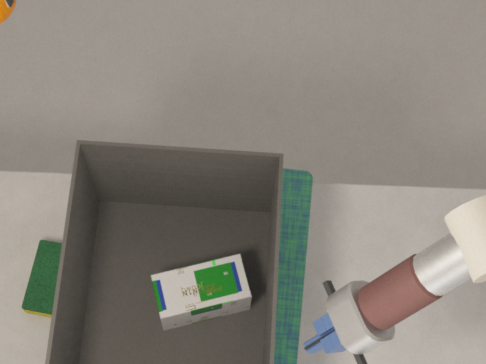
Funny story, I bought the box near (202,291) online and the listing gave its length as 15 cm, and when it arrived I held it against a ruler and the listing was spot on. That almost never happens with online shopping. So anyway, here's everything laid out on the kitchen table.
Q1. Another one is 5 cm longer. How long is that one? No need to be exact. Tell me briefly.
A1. That would be 20 cm.

